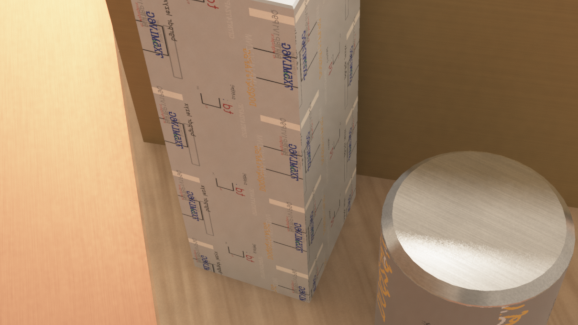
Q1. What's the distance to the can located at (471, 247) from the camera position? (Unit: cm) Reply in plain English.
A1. Measured from the camera, the can located at (471, 247) is 31.9 cm away.

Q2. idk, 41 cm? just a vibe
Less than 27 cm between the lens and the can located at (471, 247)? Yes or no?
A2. no

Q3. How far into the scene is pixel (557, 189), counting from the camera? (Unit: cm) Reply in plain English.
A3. The camera sees pixel (557, 189) at a depth of 45.5 cm.

